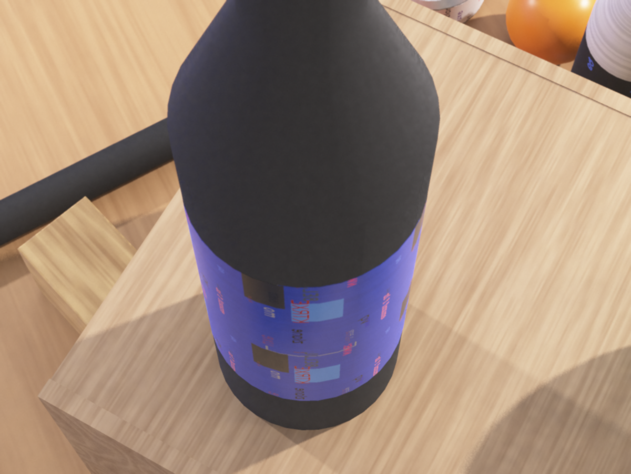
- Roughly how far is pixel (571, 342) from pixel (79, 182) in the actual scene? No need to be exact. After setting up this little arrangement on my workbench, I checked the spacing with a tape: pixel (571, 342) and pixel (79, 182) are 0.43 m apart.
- 0.43 m
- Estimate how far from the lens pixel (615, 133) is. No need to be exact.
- 0.67 m
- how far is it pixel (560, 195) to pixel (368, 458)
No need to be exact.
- 0.18 m
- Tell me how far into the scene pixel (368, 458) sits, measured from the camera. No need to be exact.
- 0.59 m
